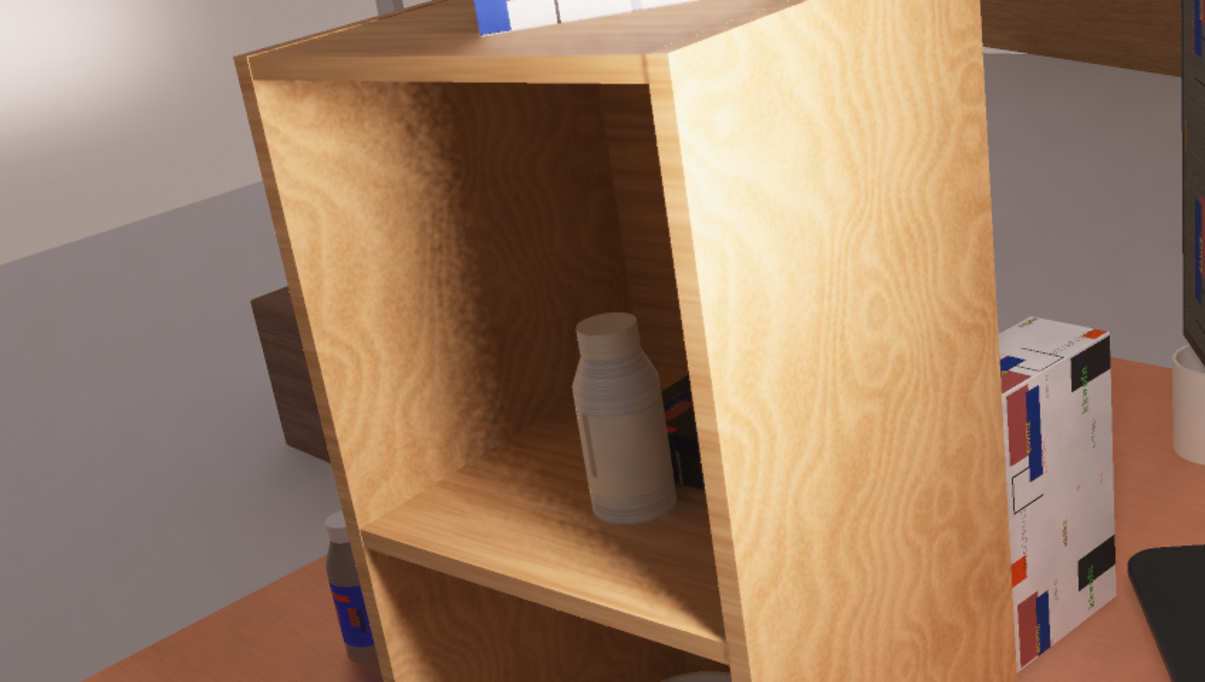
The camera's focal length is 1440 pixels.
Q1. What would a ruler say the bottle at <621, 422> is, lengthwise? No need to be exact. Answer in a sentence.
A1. I make the bottle at <621, 422> about 11 cm.

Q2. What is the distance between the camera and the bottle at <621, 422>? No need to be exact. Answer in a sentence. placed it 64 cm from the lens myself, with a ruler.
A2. The depth is 64 cm.

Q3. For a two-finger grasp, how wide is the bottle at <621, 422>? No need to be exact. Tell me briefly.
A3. 4 cm wide.

